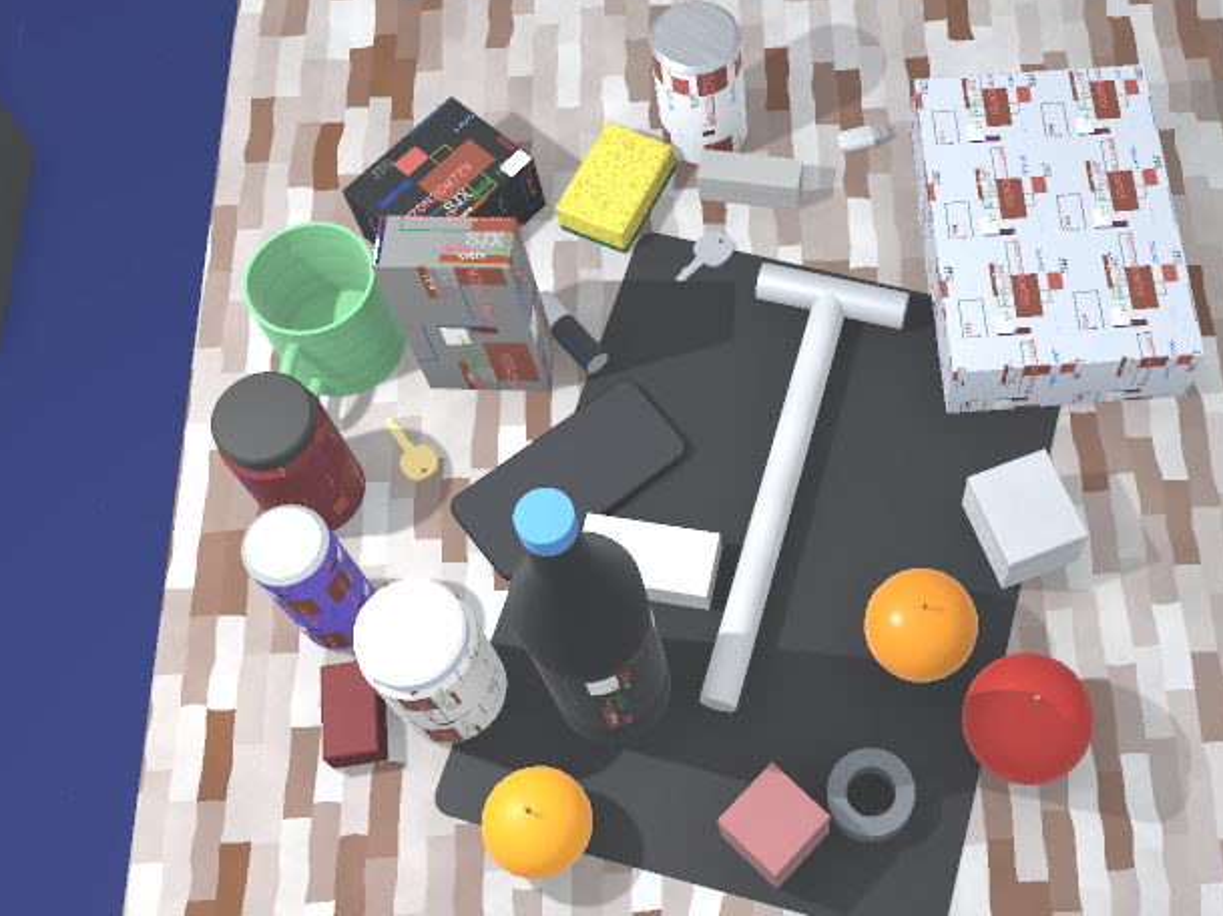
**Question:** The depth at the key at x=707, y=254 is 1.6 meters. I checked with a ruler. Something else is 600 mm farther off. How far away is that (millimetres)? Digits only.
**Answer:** 2200

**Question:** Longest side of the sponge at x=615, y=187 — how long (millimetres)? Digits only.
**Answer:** 124

